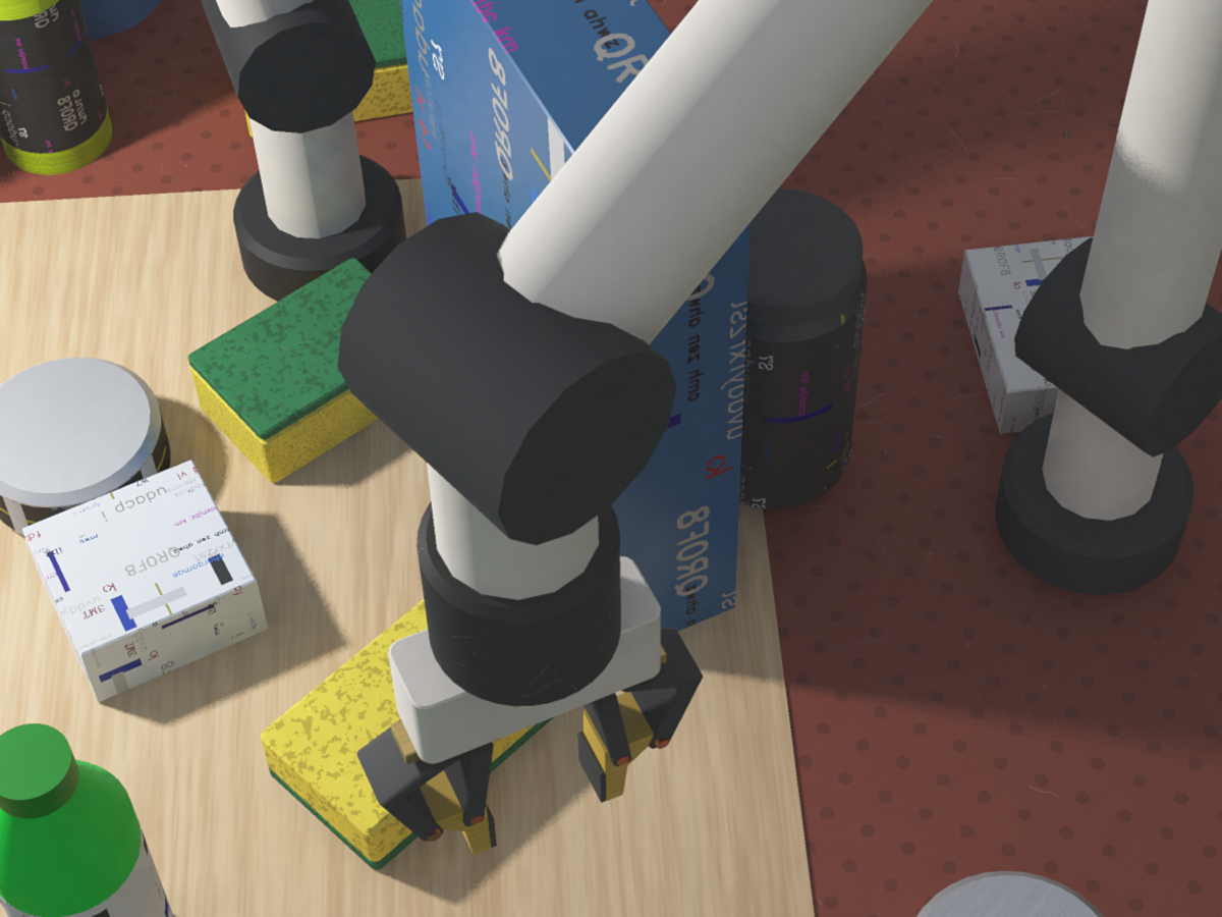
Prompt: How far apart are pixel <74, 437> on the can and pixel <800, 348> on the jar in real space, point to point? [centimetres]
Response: Approx. 32.6 centimetres

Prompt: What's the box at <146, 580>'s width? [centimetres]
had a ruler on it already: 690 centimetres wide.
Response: About 7.9 centimetres, going by the photo. Is 690 centimetres a typo?

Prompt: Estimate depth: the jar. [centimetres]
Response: Approx. 94.4 centimetres

